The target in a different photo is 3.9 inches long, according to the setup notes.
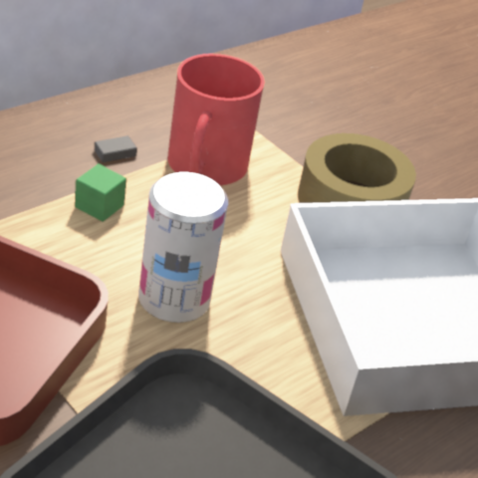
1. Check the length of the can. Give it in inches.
5.2 inches
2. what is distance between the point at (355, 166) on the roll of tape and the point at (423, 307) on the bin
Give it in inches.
7.9 inches
